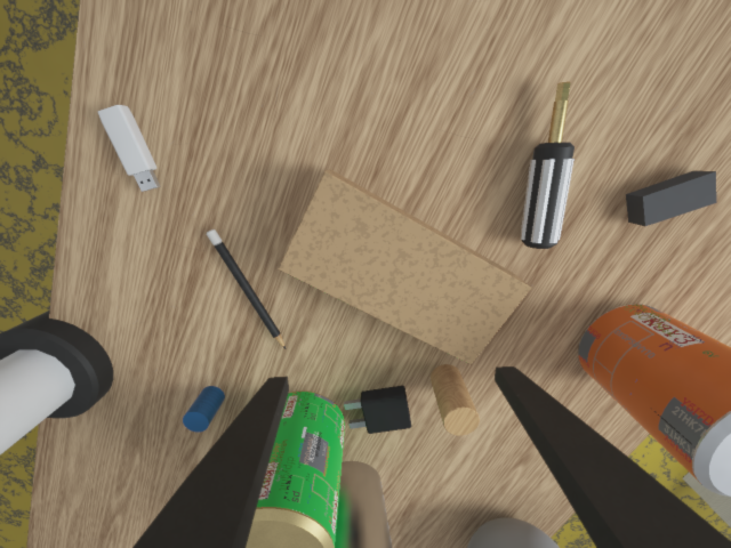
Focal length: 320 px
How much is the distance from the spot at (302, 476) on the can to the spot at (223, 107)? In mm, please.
250 millimetres.
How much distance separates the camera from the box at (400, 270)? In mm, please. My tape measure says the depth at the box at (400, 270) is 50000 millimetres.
I think there's been a mix-up: it looks like 214 millimetres, not 50000 millimetres.
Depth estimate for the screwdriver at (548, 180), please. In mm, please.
204 millimetres.
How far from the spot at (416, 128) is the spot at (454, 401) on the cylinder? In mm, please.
197 millimetres.
